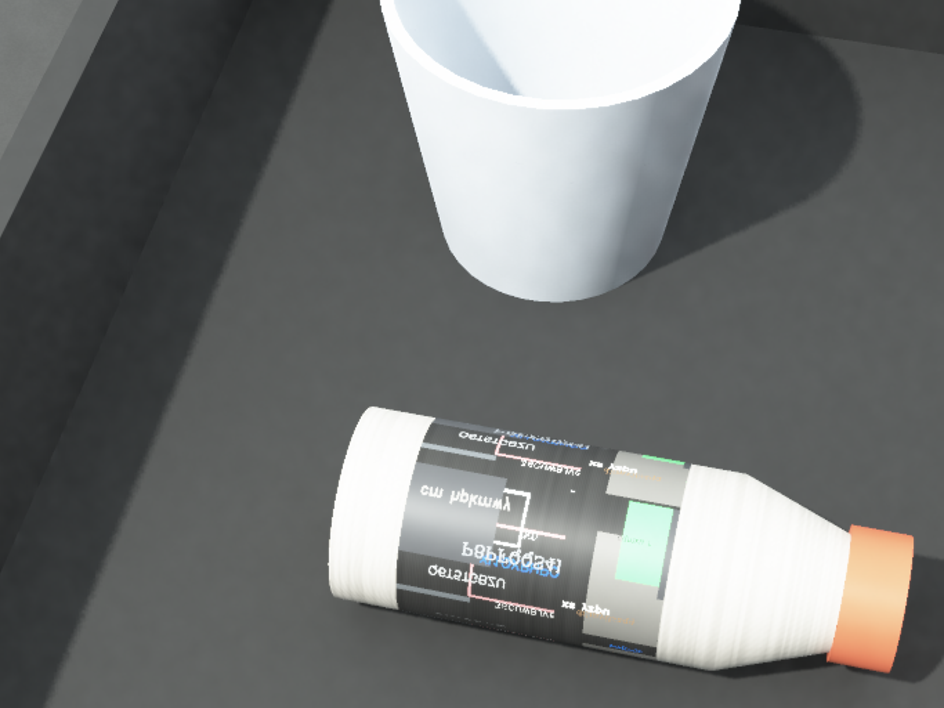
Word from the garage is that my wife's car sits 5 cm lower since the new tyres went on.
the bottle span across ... 4.2 cm
